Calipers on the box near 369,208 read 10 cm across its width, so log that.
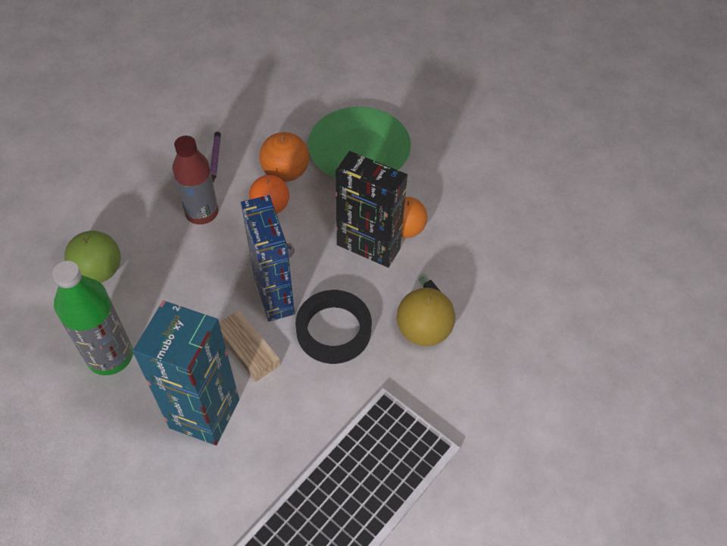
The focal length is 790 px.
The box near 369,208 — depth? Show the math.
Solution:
Actual span = 10.0 cm (your figure)
Endpoints: (336, 206), (403, 212)
Apparent span = sqrt((403 - 336)^2 + (212 - 206)^2) = 67 px
Distance = focal length * actual span / apparent span = 790 * 10.0 / 67 = 117.9 cm
